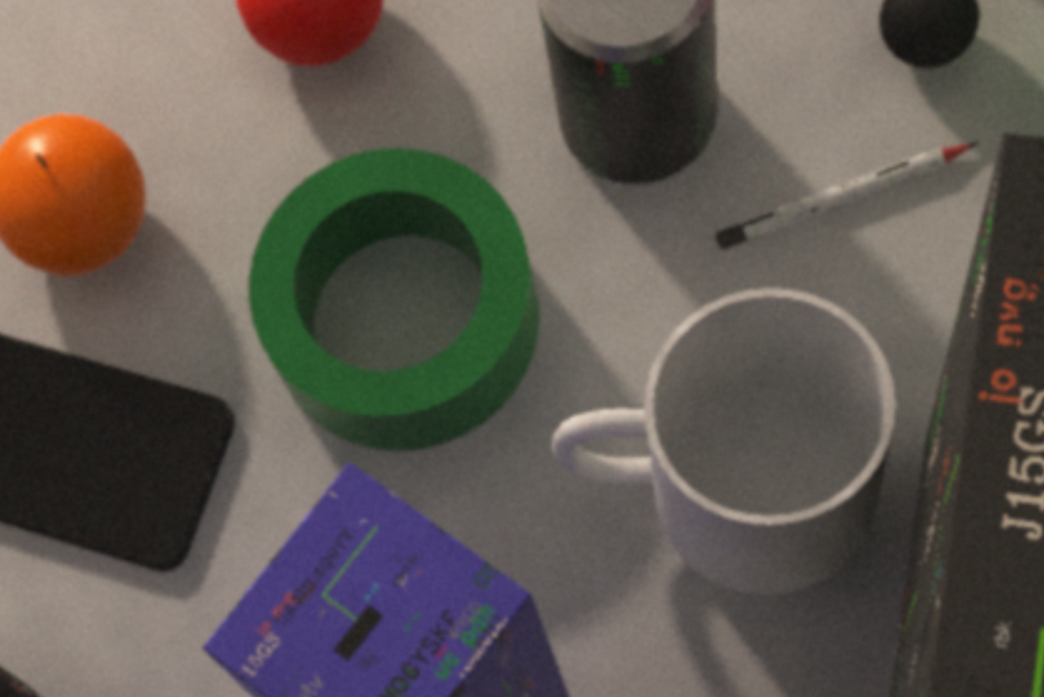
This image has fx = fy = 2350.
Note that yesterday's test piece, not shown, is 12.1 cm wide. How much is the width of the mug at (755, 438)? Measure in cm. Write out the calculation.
Distance from the camera: about 85.8 cm
Edge pixels: (659, 353), (871, 520)
Apparent size = sqrt((871 - 659)^2 + (520 - 353)^2) = 270 px
Actual size = distance from the camera * apparent size / focal length = 85.8 * 270 / 2350 = 9.9 cm
